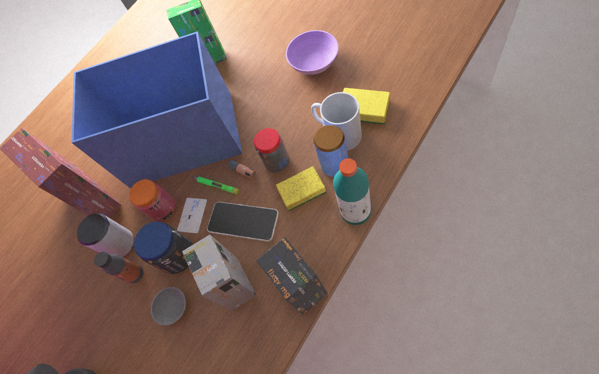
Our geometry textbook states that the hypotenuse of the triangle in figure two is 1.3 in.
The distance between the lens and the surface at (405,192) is 61 in.
